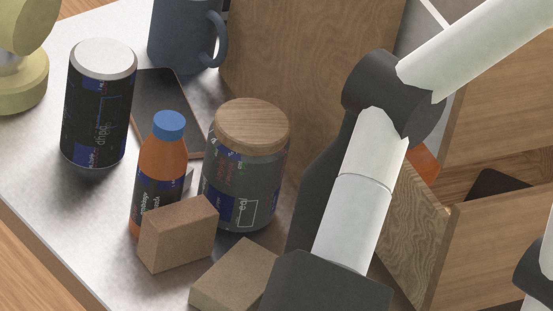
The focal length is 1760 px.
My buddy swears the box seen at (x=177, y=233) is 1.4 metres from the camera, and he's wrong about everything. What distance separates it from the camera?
1.63 metres

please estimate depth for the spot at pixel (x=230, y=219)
1.7 metres

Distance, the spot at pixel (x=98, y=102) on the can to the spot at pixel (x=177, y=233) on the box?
0.16 metres

